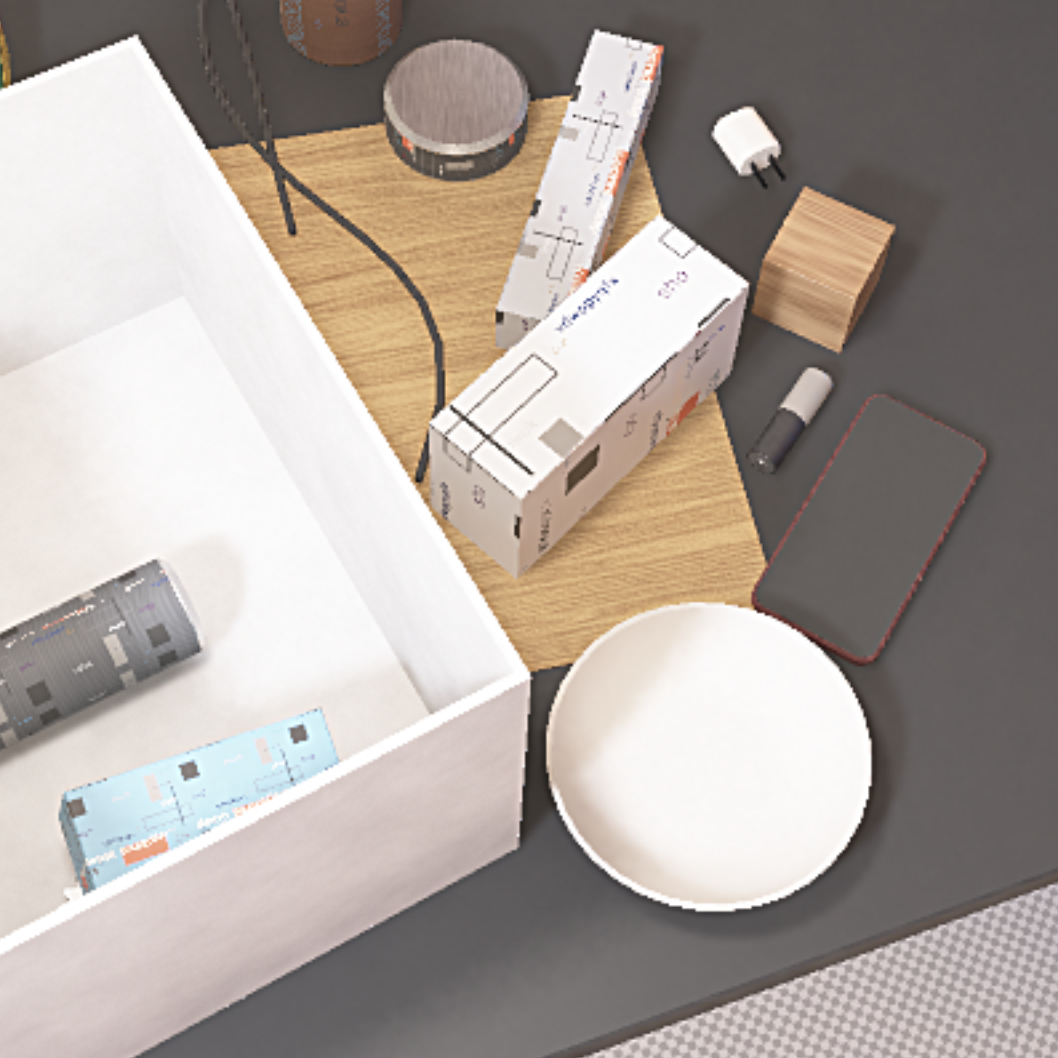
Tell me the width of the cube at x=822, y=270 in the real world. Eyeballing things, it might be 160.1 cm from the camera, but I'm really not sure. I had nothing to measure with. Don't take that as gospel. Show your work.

Distance ≈ 116.5 cm
Opposite edges: (772, 246), (869, 290)
Apparent size = √((869 − 772)² + (290 − 246)²) = 107 px
Focal length ≈ 2110 px
Actual size = distance × apparent size ÷ focal length = 116.5 × 107 ÷ 2110 = 5.9 cm
